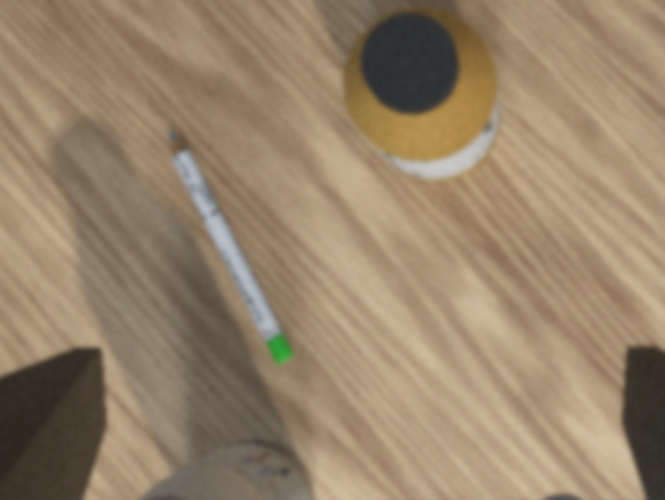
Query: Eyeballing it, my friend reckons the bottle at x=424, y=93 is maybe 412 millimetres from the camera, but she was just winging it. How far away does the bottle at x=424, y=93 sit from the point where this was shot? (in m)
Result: Close to 0.351 m.
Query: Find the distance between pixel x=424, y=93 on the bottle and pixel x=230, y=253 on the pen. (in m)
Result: approx 0.148 m
